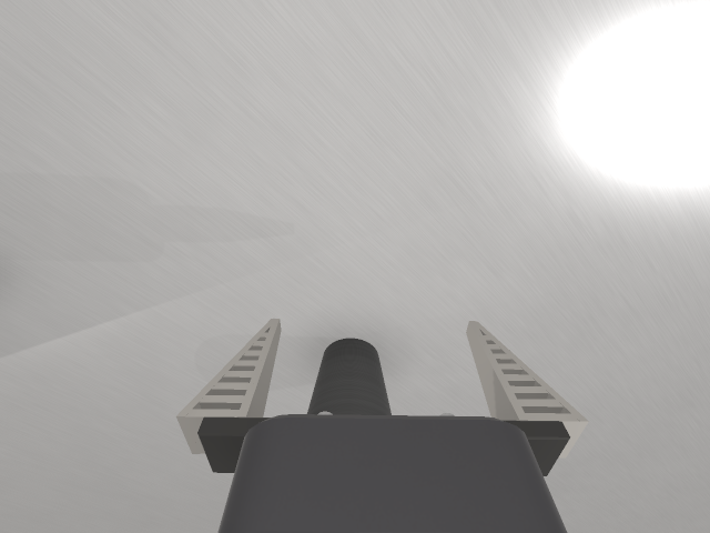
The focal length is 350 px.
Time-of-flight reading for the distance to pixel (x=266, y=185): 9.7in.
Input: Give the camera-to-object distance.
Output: 9.7in.
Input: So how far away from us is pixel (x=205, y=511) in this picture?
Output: Approximately 20.6in.
